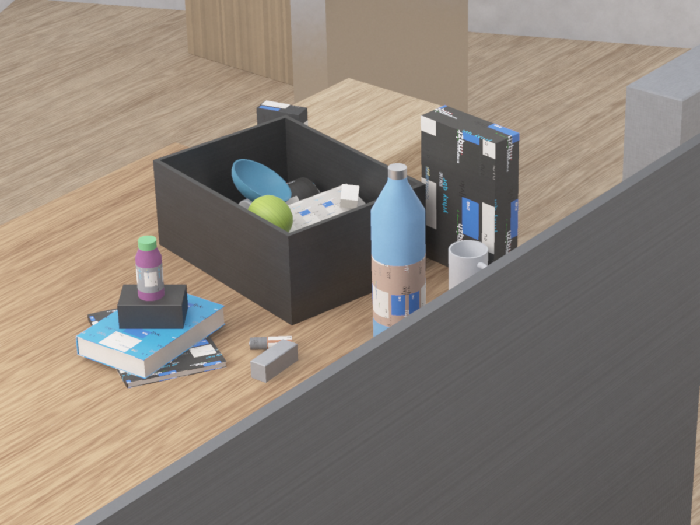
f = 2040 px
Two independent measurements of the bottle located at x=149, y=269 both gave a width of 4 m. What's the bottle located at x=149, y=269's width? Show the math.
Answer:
4 m can't be right, so I'll go by the picture.
Distance from the camera ≈ 332.2 cm
Endpoints: (136, 269), (162, 267)
Size in the image = sqrt((162 - 136)^2 + (269 - 267)^2) = 26 px
Actual size = distance from the camera * size in the image / focal length = 332.2 * 26 / 2040 = 4.2 cm
